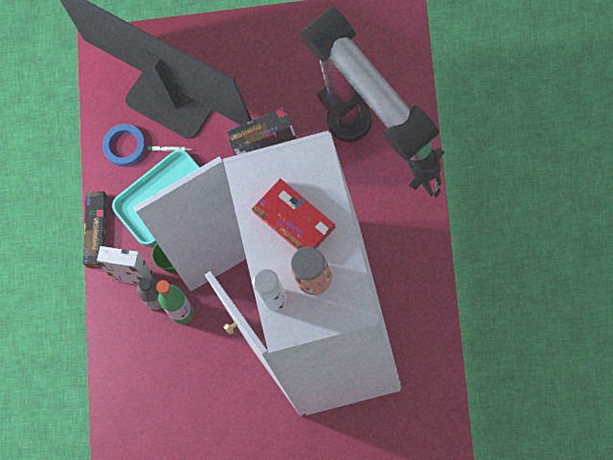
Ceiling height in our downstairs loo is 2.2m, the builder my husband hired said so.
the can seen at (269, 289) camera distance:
3.4m.
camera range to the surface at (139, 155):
4.4m.
